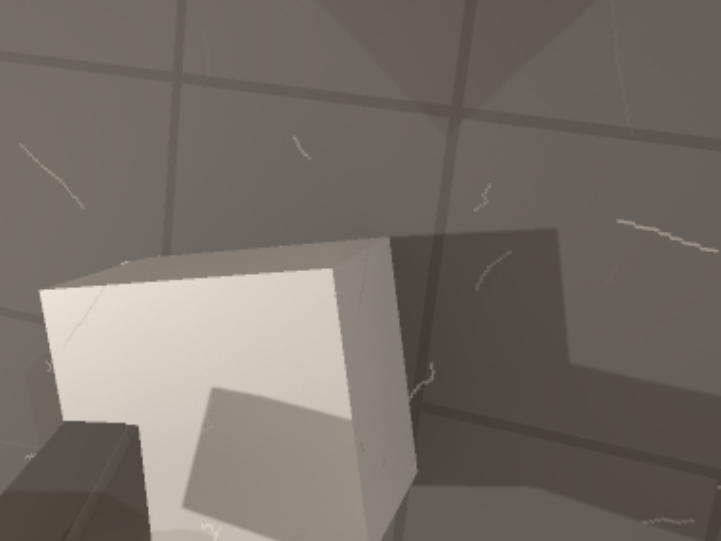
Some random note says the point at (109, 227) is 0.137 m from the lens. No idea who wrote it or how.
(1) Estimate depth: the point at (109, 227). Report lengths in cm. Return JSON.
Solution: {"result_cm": 14.1}
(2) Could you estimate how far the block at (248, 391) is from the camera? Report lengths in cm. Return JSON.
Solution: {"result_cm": 10.7}
